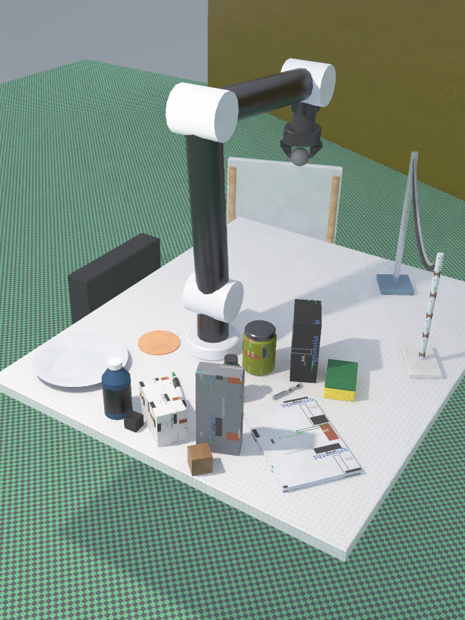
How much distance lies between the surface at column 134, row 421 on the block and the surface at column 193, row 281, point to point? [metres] 0.4 metres.
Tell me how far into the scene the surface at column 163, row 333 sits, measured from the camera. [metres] 1.9 metres.
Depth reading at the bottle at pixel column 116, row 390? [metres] 1.6 metres.
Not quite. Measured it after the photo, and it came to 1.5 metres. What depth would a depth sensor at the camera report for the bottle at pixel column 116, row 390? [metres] 1.5 metres.
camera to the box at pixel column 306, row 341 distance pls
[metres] 1.6 metres.
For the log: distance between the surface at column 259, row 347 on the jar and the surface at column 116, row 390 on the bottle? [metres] 0.3 metres.
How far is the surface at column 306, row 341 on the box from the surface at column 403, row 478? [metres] 1 metre.
